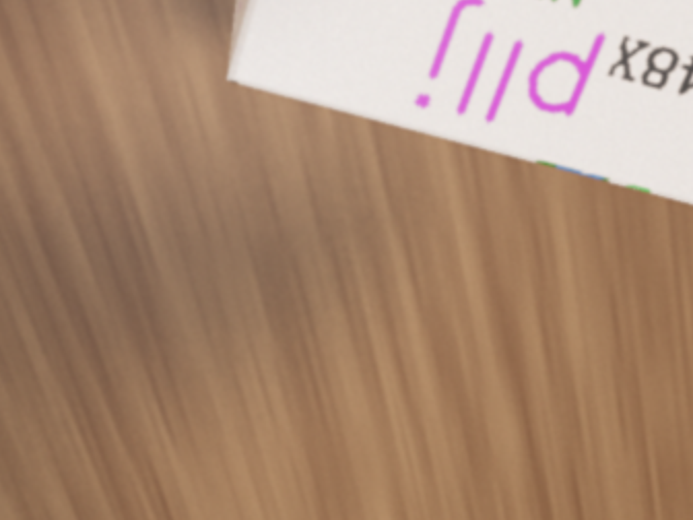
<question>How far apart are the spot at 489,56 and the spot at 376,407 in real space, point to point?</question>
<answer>11.5 cm.</answer>
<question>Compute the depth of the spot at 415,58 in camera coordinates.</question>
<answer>13.5 cm.</answer>
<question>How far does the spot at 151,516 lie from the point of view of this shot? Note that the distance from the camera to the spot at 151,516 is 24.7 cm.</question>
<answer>24.7 cm.</answer>
